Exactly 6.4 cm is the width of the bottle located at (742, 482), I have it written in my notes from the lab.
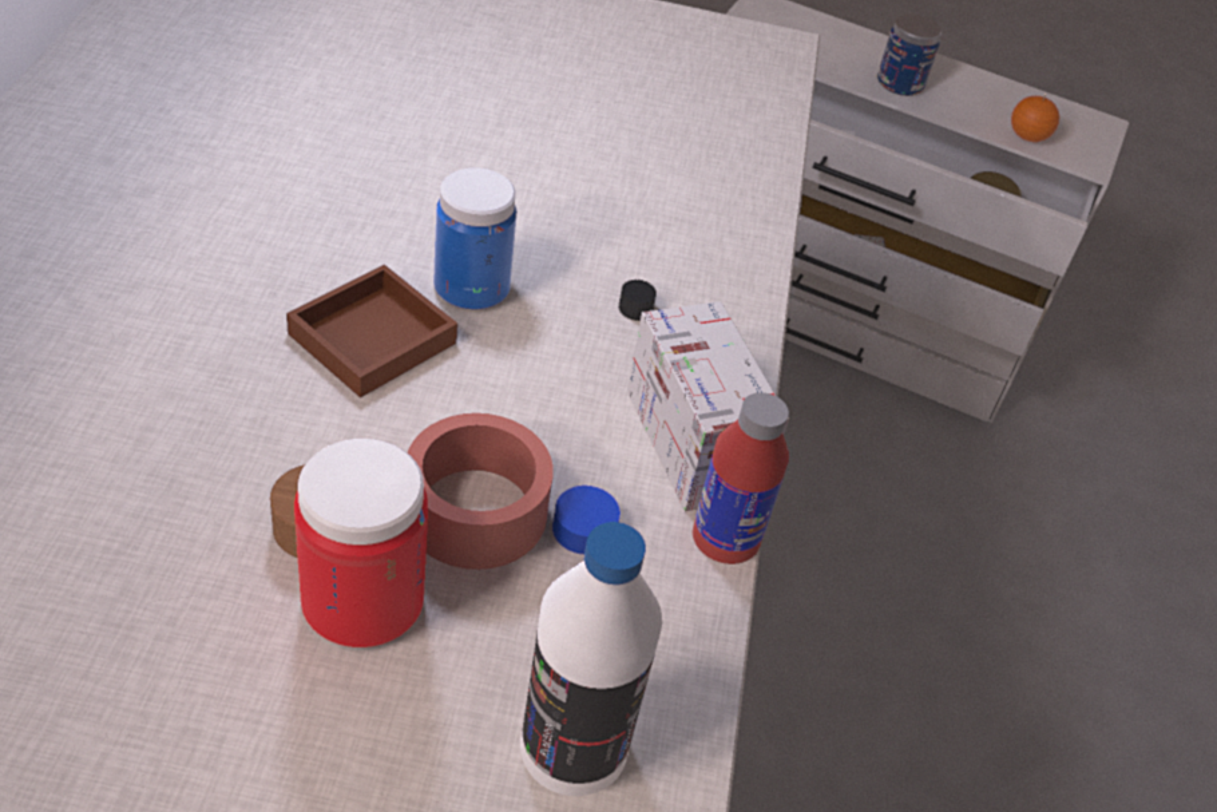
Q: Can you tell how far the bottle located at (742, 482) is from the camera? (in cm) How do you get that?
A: True size = 6.4 cm (given)
Edge pixels: (709, 466), (779, 489)
Size in the image = sqrt((779 - 709)^2 + (489 - 466)^2) = 74 px
Focal length ≈ 1310 px
Depth = focal length * true size / size in the image = 1310 * 6.4 / 74 = 113.3 cm
